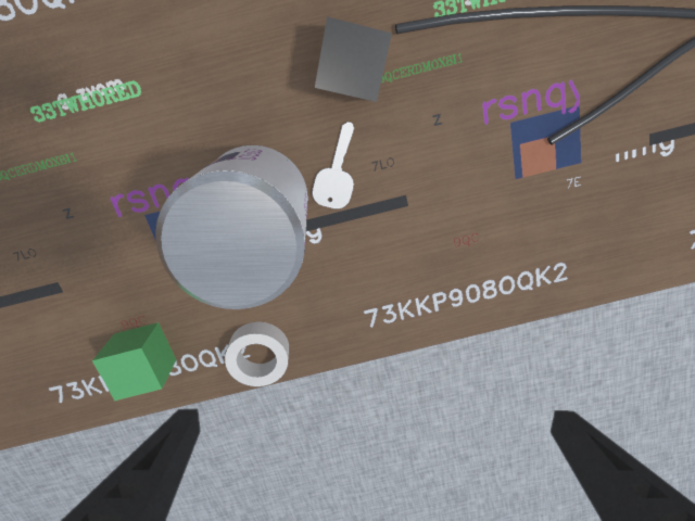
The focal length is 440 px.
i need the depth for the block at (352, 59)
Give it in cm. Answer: 25.5 centimetres
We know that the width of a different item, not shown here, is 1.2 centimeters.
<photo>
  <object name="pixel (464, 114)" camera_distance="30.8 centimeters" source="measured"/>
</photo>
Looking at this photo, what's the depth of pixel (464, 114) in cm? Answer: 30.8 centimetres
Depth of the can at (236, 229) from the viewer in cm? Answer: 21.4 centimetres
